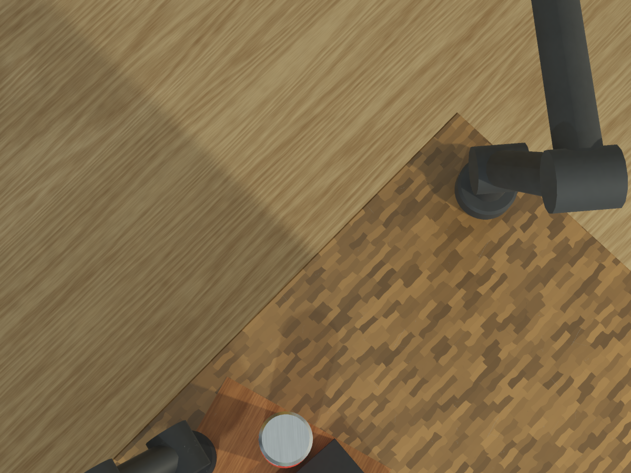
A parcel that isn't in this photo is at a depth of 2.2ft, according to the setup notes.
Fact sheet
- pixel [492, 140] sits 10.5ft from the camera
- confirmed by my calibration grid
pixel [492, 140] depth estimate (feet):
10.5
